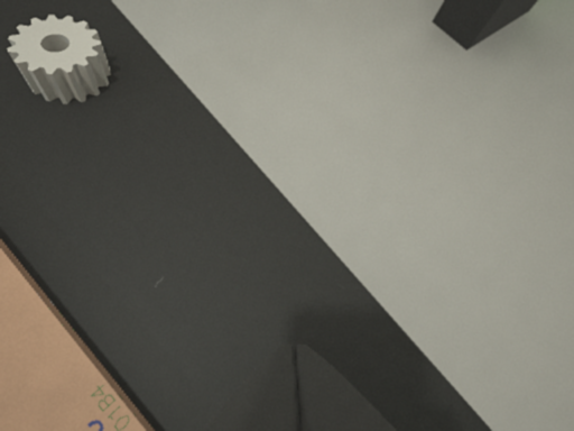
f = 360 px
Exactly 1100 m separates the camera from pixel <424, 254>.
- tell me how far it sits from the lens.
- I think there's been a mix-up: it looks like 1125 mm, not 1100 m.
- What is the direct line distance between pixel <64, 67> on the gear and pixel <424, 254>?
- 1121 mm
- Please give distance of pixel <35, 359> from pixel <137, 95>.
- 123 mm
